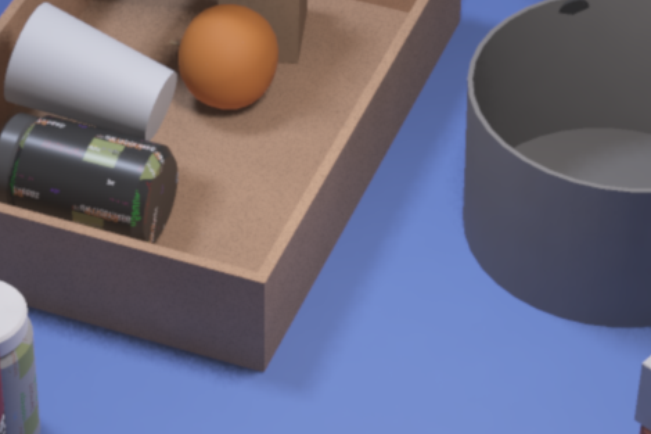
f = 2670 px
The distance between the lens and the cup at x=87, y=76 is 5.6 ft.
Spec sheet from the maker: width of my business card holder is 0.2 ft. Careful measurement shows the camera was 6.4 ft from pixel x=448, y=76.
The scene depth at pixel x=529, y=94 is 6.1 ft.
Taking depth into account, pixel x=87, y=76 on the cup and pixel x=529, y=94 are 1 ft apart.
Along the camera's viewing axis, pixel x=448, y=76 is 6.4 ft out.
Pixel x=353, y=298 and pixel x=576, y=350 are 0.5 ft apart.
